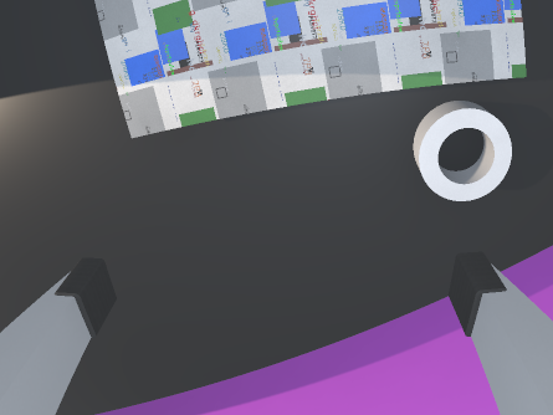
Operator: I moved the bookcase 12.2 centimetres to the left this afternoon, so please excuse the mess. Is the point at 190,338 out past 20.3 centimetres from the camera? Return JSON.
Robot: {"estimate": true}
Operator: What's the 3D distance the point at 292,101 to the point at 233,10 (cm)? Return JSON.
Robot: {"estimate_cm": 5.3}
